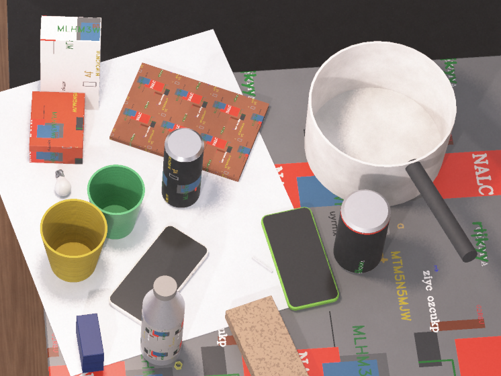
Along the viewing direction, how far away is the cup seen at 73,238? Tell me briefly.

Roughly 3.64 m.

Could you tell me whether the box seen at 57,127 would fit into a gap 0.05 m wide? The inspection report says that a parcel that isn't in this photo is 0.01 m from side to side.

No.

